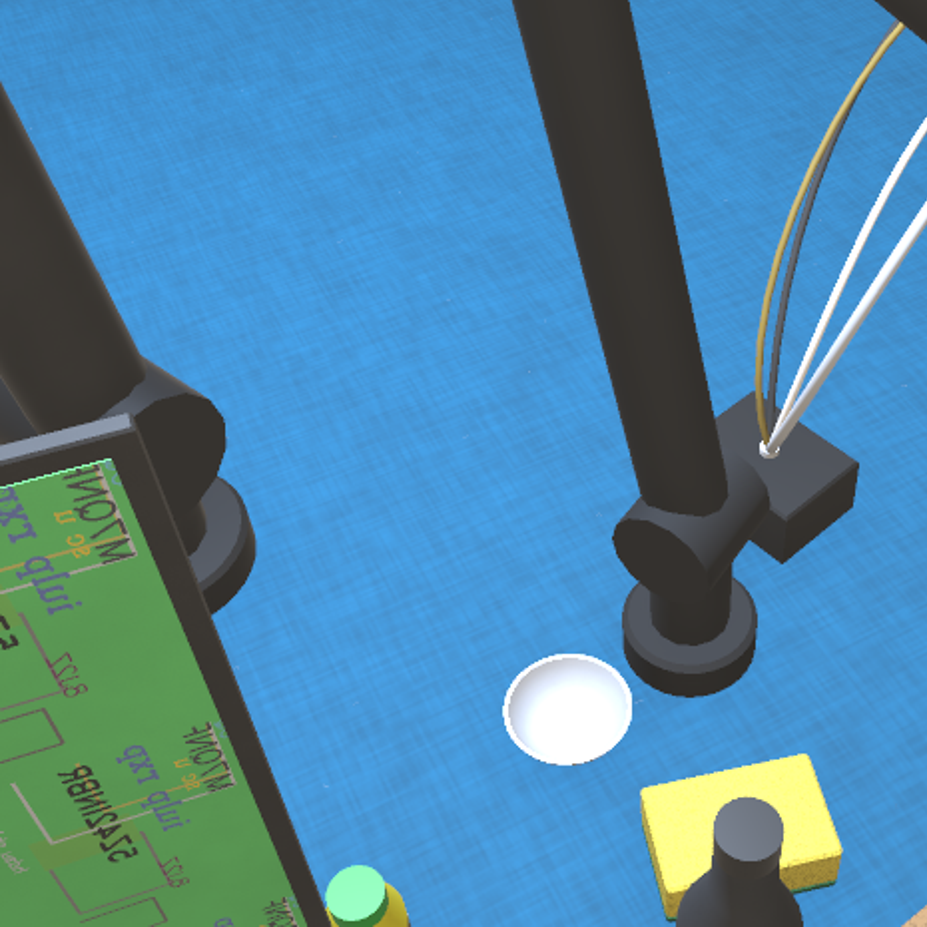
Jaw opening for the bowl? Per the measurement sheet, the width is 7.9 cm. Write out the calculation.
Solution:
Real size = 7.9 cm (as stated)
There's nothing to calculate: the width is 7.9 cm.
